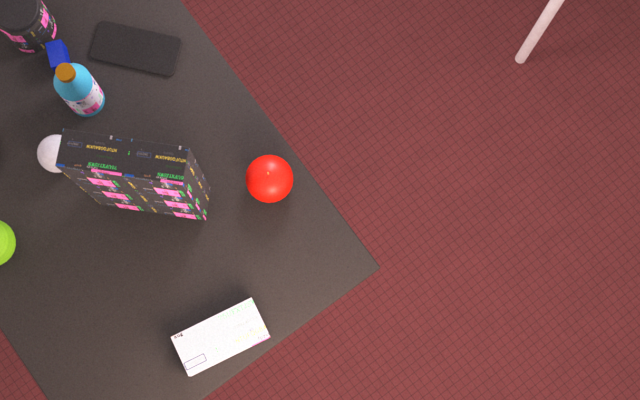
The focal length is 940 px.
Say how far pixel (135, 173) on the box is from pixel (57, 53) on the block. about 0.41 metres
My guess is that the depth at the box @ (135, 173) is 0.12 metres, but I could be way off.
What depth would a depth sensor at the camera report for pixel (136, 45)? about 1.66 metres
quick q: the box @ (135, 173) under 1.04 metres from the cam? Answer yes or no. no
